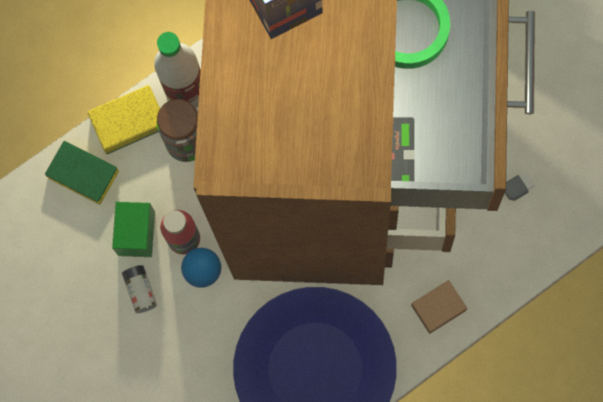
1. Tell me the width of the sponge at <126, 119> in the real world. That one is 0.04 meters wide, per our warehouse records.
0.04 meters.
